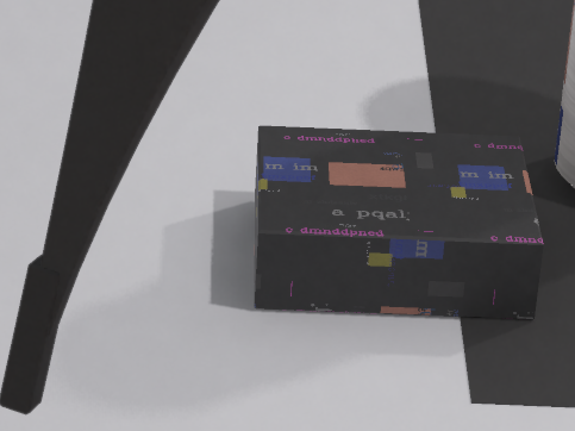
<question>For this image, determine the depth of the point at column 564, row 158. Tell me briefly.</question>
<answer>Roughly 30.2 inches.</answer>
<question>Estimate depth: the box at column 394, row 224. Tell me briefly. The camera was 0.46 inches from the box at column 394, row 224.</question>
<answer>About 27.1 inches, going by the photo. Is 0.46 inches a typo?</answer>
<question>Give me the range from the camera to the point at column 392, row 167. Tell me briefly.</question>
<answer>Somewhere near 28.4 inches.</answer>
